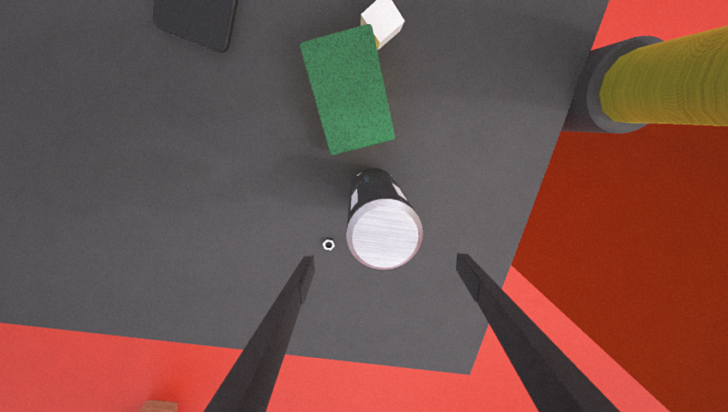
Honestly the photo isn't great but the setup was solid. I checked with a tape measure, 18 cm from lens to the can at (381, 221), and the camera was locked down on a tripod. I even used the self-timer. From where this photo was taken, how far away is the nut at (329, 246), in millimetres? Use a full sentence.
The nut at (329, 246) is at a depth of 329 mm.
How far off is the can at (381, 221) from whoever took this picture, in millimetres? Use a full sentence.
The distance between the lens and the can at (381, 221) is 180 mm.
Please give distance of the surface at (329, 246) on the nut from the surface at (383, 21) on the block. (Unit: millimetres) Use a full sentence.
The direct distance between the surface at (329, 246) on the nut and the surface at (383, 21) on the block works out to 240 mm.
